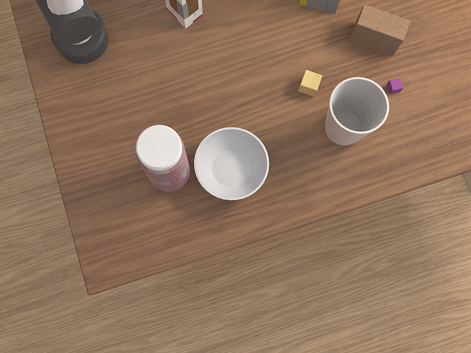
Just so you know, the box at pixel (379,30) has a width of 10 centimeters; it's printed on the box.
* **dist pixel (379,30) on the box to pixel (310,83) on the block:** 16.9 centimeters
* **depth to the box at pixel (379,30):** 109.3 centimeters
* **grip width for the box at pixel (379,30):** 10 centimeters
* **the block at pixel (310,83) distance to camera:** 110.8 centimeters
